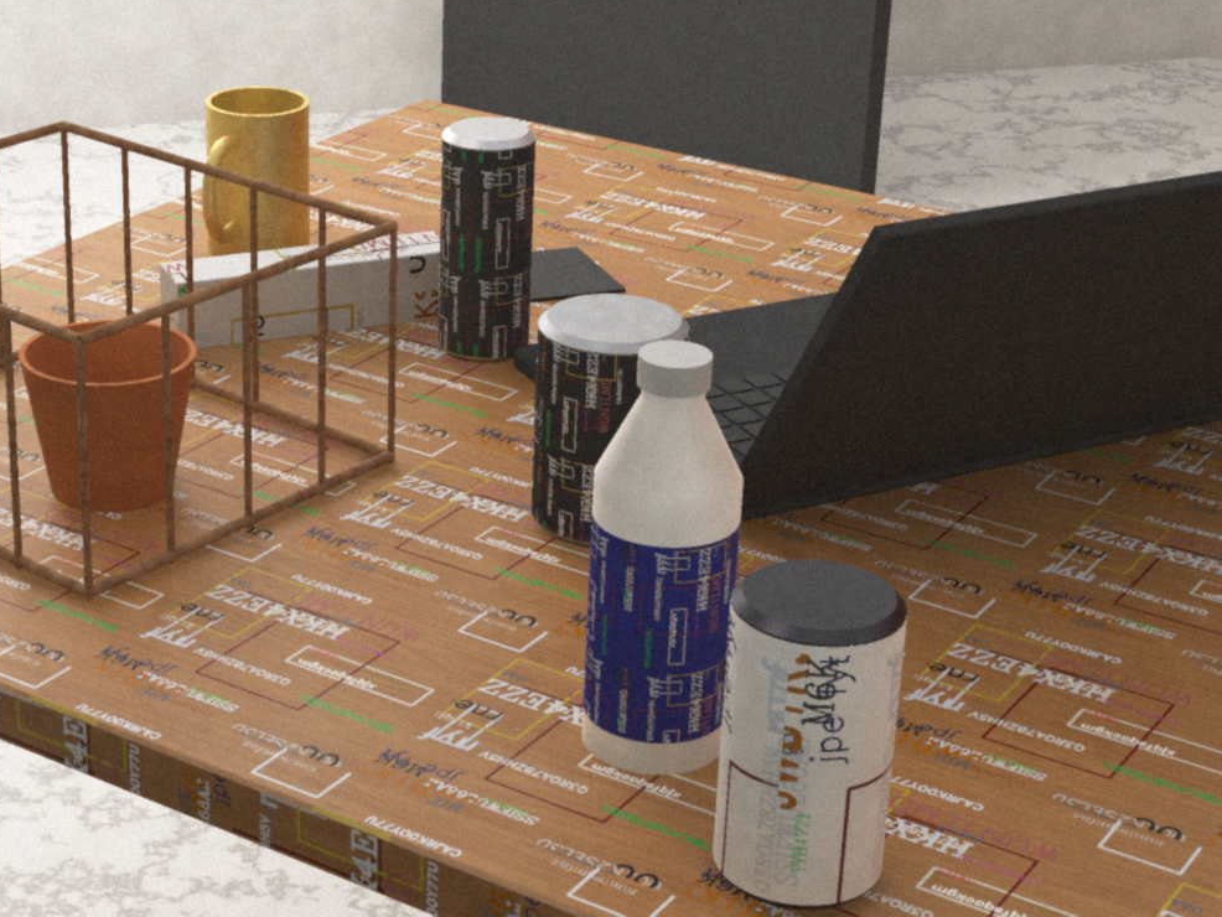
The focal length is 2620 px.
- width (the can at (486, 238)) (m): 0.05
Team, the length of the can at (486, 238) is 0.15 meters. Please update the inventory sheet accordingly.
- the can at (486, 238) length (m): 0.15
